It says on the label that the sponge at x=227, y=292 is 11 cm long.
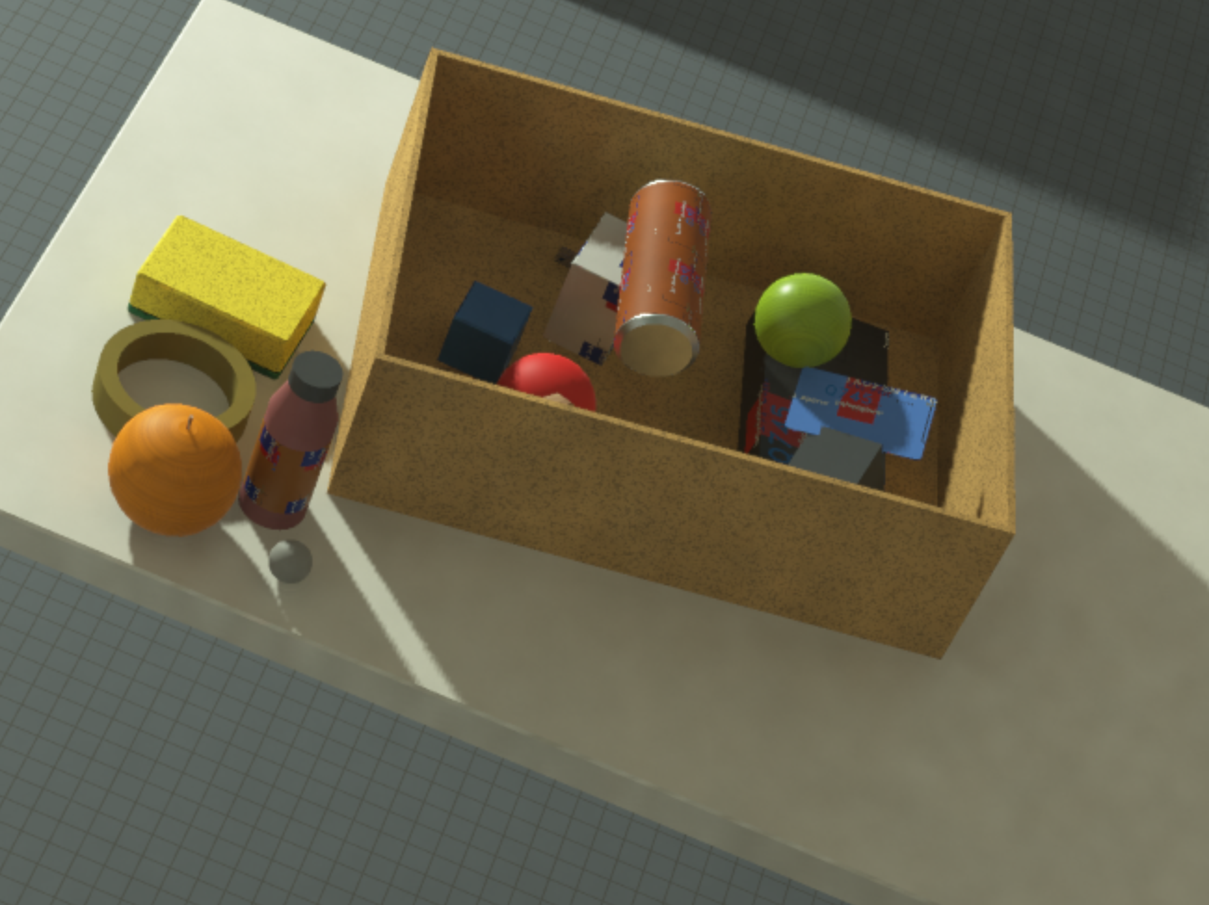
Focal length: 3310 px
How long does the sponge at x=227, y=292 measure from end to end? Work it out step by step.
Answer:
Actual size ≈ 11.0 cm (from the question)
There's nothing to calculate: the length is 11.0 cm.
